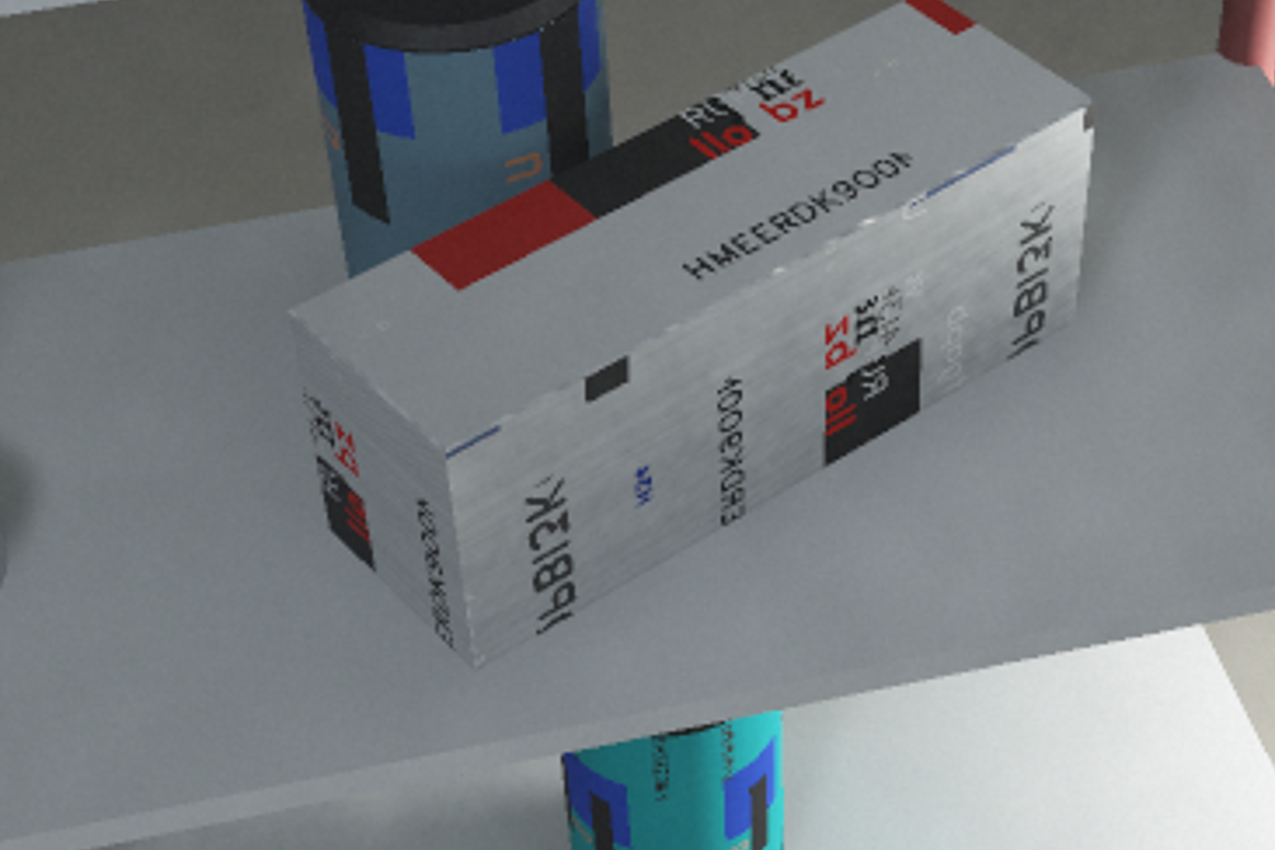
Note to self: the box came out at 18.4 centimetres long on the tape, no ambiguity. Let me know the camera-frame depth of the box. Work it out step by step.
True size = 18.4 cm (as stated)
Opposite edges: (329, 517), (1090, 131)
Apparent size = sqrt((1090 - 329)^2 + (517 - 131)^2) = 853 px
Focal length: about 2650 px
Depth = focal length * true size / apparent size = 2650 * 18.4 / 853 = 57.2 cm
